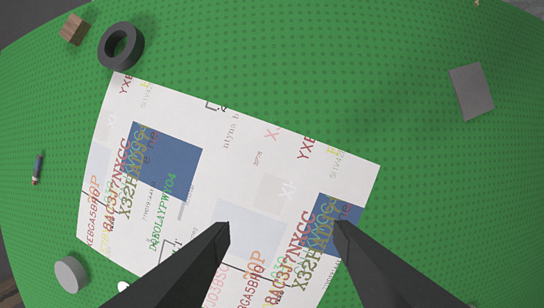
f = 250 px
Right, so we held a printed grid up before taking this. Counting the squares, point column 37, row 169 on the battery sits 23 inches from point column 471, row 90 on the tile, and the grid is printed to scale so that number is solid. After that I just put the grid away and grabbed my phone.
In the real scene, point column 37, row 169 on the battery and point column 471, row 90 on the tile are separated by 23 inches, point to point.
